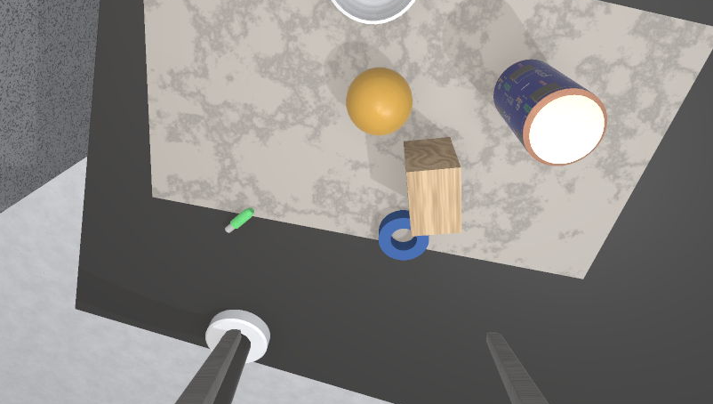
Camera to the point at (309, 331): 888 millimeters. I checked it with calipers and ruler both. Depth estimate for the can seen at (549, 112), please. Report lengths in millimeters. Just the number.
473
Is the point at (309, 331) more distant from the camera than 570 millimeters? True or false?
True.
